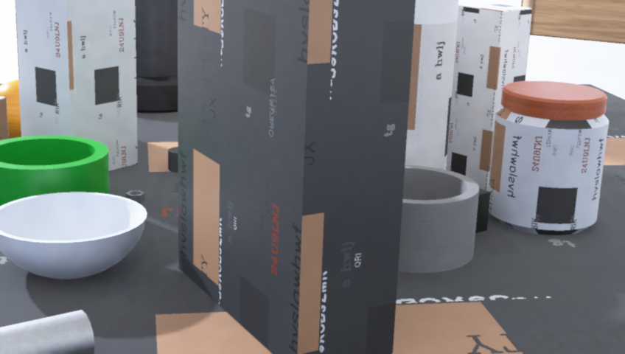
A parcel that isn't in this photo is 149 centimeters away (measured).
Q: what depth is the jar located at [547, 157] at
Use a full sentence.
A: The range from the camera to the jar located at [547, 157] is 70.2 centimeters.
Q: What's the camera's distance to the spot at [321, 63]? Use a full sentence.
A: Seen from the camera, the spot at [321, 63] lies at a depth of 45.8 centimeters.
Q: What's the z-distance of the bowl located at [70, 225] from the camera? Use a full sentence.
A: The bowl located at [70, 225] is at a depth of 66.4 centimeters.
